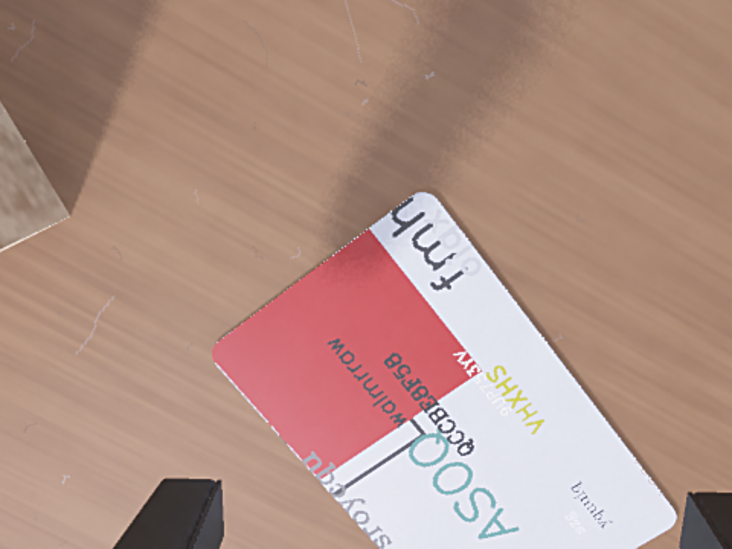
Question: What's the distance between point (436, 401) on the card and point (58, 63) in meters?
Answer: 0.093

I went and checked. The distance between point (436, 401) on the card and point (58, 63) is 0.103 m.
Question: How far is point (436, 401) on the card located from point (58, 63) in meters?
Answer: 0.103

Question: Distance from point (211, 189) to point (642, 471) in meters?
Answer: 0.111

